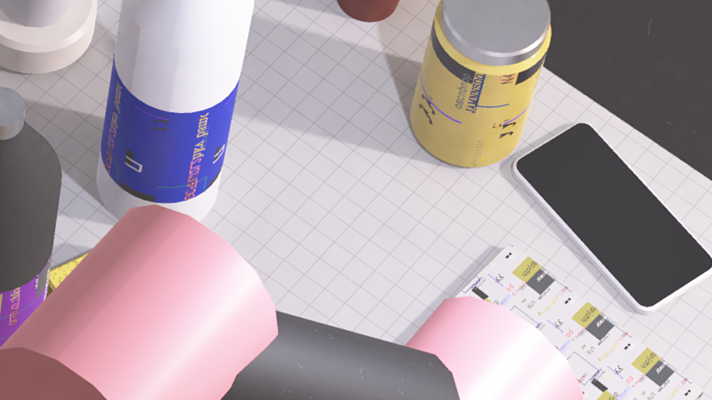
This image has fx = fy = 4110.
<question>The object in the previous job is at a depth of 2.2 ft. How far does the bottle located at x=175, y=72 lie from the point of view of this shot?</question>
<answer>It's roughly 9.1 ft from the lens.</answer>
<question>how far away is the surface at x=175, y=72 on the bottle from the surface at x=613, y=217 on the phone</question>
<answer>It's about 1.3 ft.</answer>
